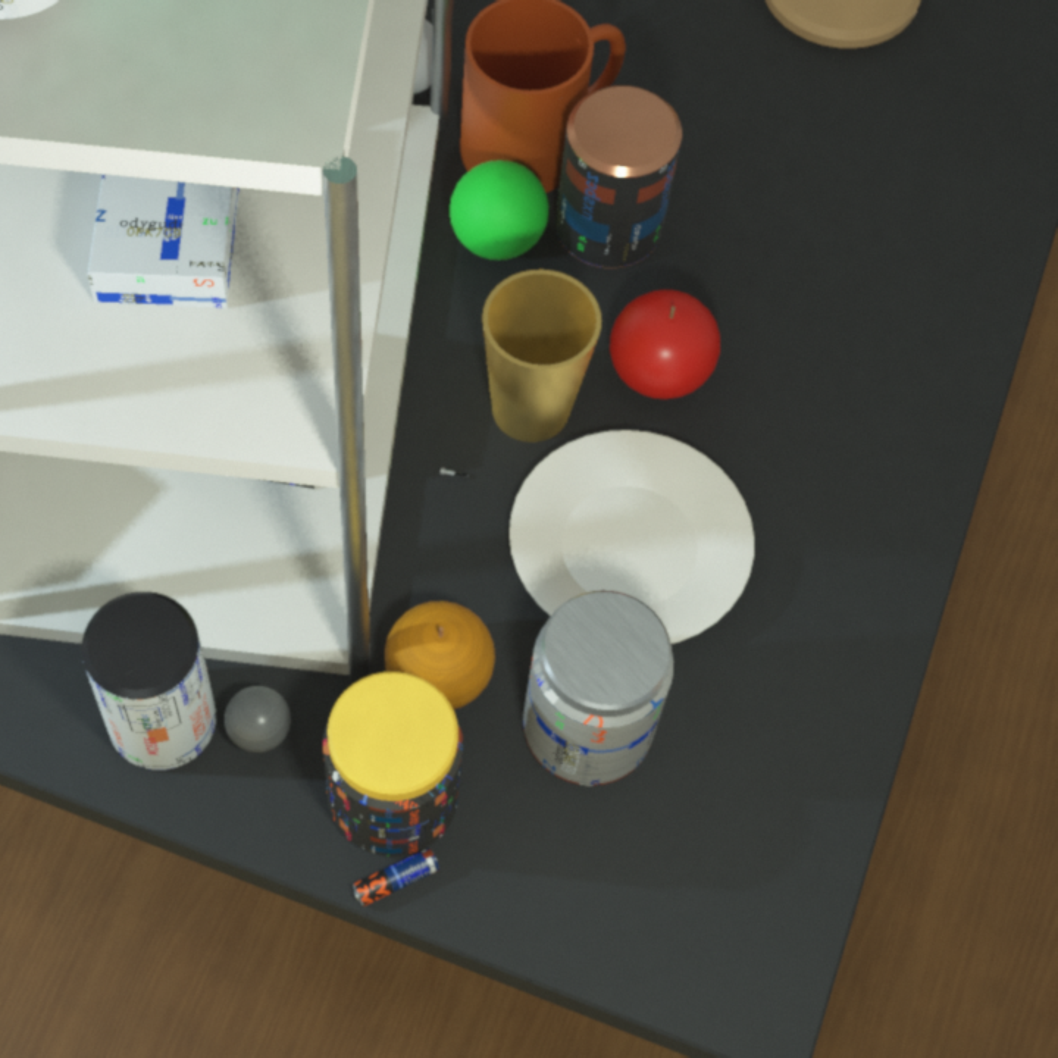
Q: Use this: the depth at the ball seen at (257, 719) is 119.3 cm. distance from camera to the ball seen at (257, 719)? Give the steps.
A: Distance ≈ 119.3 cm (from the question)
So the depth is 119.3 cm.
